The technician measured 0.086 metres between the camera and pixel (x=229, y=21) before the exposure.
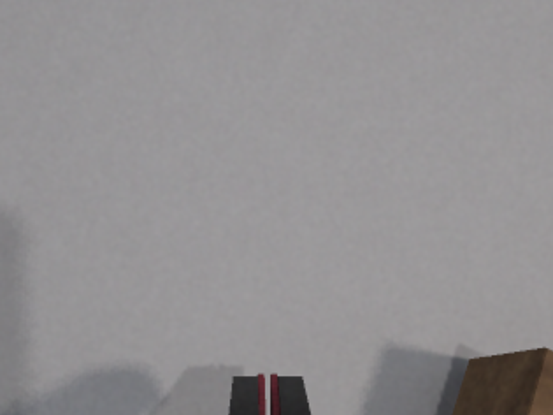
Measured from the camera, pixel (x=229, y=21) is 0.086 metres away.
